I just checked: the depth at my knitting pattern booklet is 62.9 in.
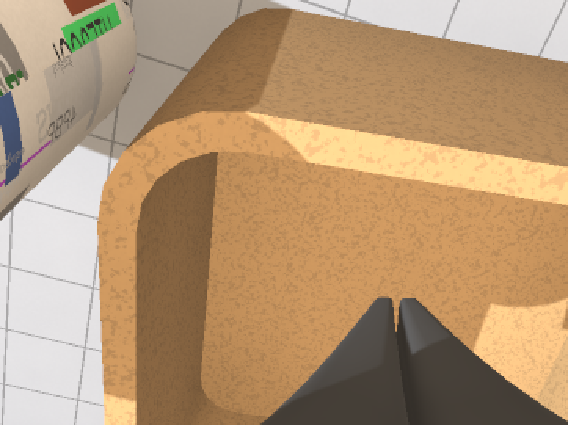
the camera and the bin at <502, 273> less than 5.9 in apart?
no

